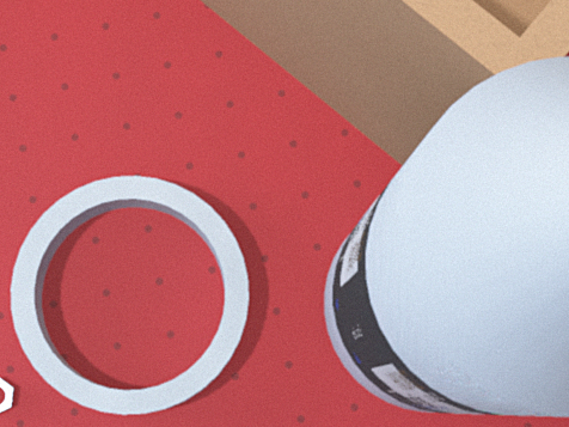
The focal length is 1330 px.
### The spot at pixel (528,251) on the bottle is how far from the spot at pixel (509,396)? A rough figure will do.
Around 2 in.

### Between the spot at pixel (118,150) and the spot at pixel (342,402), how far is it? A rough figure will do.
Around 6 in.

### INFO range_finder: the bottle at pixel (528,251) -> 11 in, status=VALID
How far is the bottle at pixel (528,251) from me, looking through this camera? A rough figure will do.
11 in.

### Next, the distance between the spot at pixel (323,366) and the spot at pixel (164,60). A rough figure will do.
Around 6 in.

